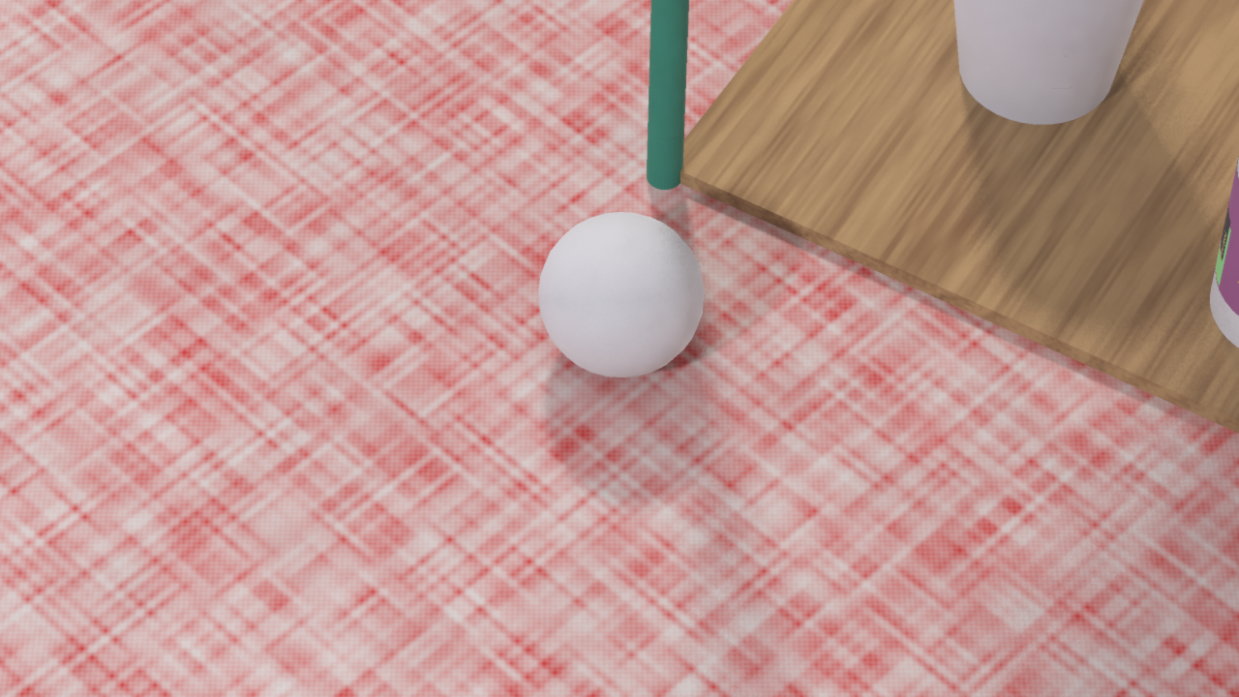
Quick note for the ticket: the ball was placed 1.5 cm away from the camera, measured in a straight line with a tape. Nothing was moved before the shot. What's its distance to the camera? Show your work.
1.5 cm can't be right, so I'll go by the picture.
True span ≈ 5.5 cm
Endpoints: (539, 294), (703, 294)
Apparent span = 703 - 539 = 164 px
Focal length ≈ 3750 px
Distance from the camera = focal length × true span / apparent span = 3750 × 5.5 / 164 = 125.8 cm
